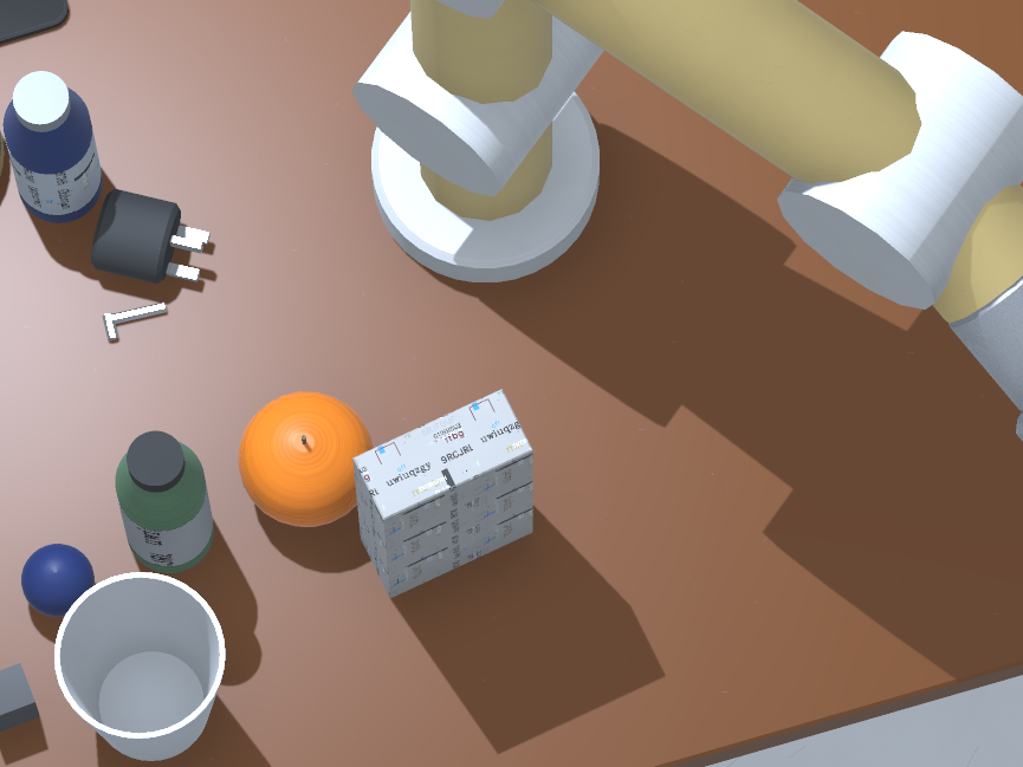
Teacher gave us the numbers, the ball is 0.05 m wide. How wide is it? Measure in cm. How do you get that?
Physical span ≈ 5.0 cm (from the question)
So the width is 5.0 cm.
